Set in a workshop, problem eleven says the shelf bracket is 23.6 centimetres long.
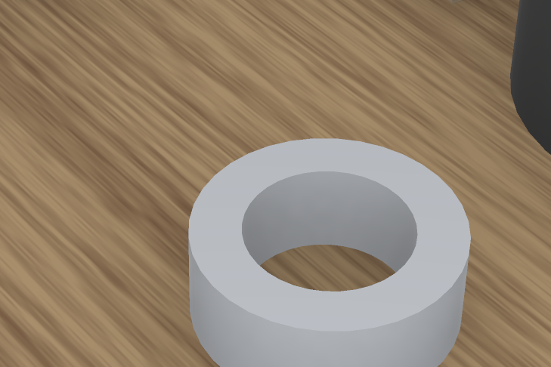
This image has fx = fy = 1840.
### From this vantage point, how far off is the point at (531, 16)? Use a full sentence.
The distance between the lens and the point at (531, 16) is 37.4 centimetres.

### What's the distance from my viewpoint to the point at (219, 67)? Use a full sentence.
The camera sees the point at (219, 67) at a depth of 40.2 centimetres.

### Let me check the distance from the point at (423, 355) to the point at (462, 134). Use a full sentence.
From the point at (423, 355) to the point at (462, 134) it is 7.1 centimetres.

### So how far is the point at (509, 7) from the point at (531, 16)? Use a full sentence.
The direct distance between the point at (509, 7) and the point at (531, 16) works out to 4.7 centimetres.

